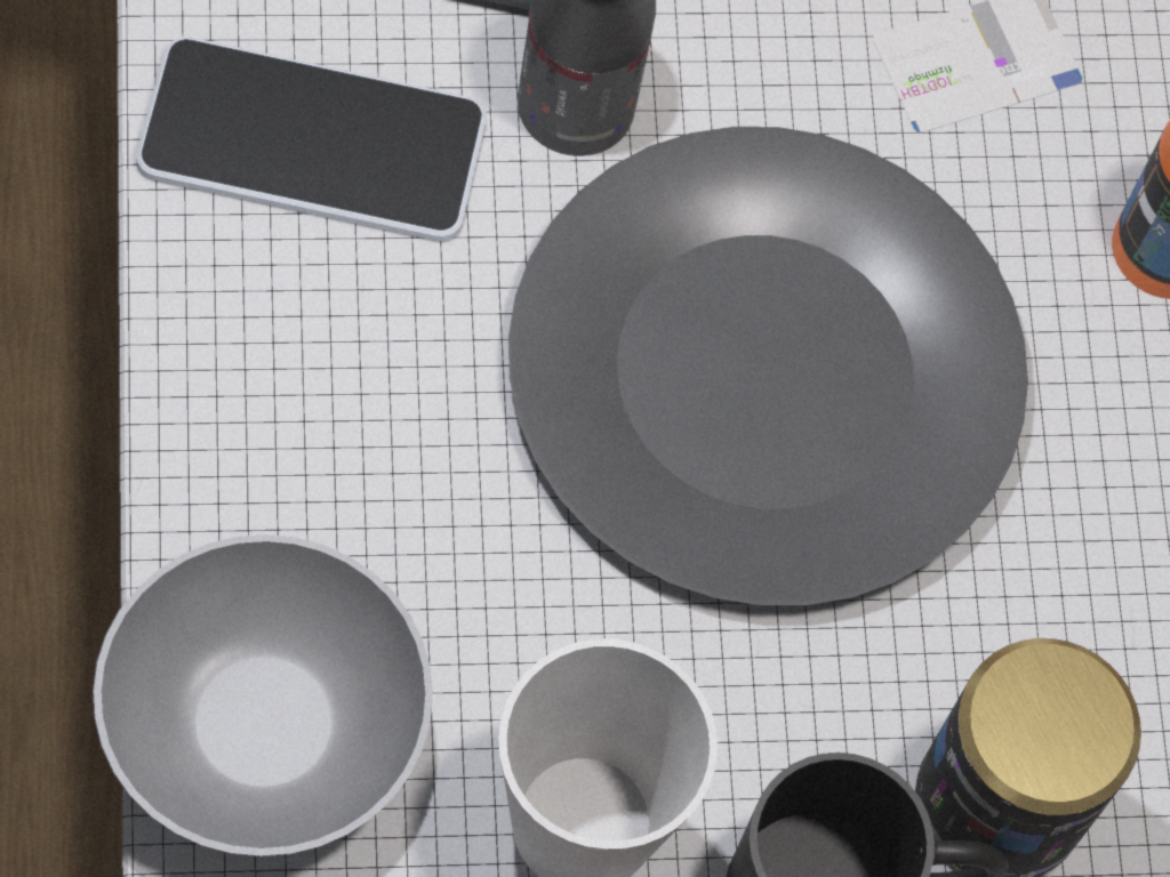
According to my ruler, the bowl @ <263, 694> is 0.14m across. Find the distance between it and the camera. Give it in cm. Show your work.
Real span = 14.0 cm (from the question)
Edge pixels: (146, 811), (378, 579)
Apparent span = sqrt((378 - 146)^2 + (811 - 579)^2) = 328 px
Focal length: about 3610 px
Depth = focal length * real span / apparent span = 3610 * 14.0 / 328 = 154.1 cm
